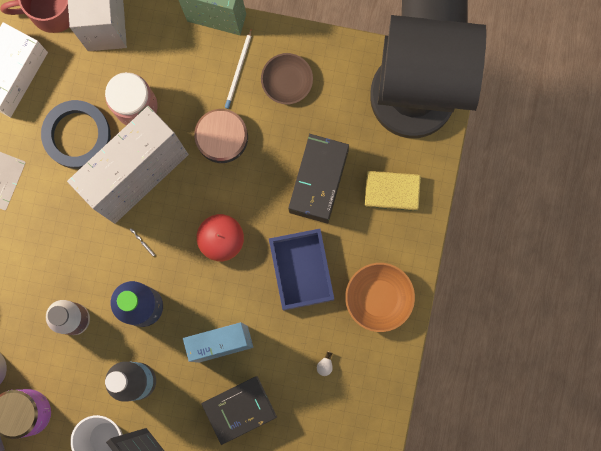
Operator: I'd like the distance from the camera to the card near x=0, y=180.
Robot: 2.32 m
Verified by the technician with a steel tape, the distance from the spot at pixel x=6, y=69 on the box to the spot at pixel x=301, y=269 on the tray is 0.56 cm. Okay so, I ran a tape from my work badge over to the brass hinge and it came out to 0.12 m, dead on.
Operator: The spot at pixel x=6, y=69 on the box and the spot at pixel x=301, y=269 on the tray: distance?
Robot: It looks closer to 0.56 m, so I'd double-check that 0.56 cm.
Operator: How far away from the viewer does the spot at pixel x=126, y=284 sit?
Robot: 2.17 m
